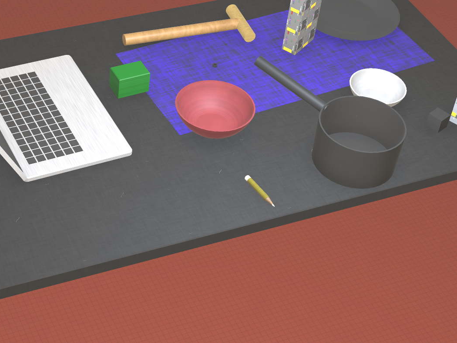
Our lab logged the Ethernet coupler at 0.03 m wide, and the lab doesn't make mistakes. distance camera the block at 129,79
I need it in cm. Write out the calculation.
Real size ≈ 8.6 cm
Endpoints: (109, 84), (149, 74)
Size in the image = √((149 − 109)² + (84 − 74)²) = 41 px
Focal length ≈ 1140 px
Distance from the camera = focal length × real size / size in the image = 1140 × 8.6 / 41 = 239.1 cm
